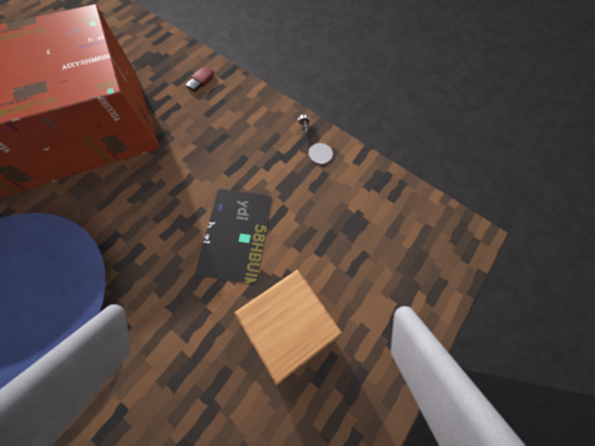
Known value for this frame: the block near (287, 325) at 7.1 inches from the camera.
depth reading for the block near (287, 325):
7.1 inches.
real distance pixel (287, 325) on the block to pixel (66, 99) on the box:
9.4 inches.
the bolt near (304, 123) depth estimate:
11.6 inches.
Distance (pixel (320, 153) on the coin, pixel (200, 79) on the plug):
6.4 inches.
